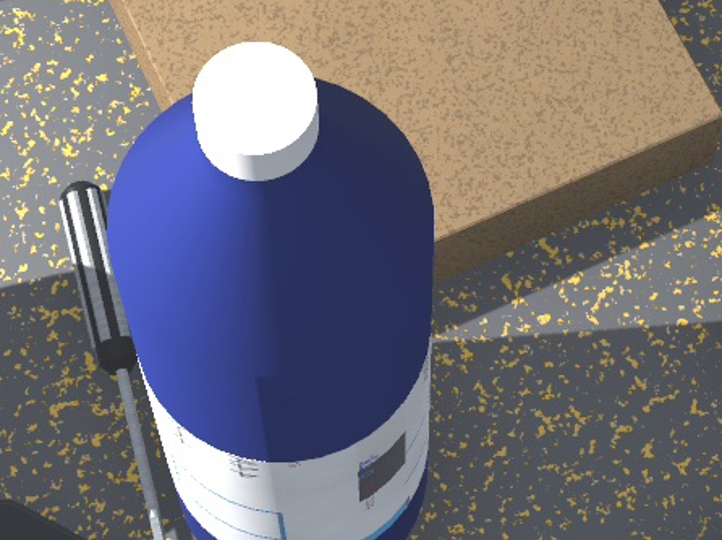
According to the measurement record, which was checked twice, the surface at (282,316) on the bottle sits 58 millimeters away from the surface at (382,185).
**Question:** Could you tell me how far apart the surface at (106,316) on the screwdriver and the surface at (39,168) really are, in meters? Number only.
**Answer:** 0.097

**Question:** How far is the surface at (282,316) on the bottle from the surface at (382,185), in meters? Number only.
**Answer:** 0.058

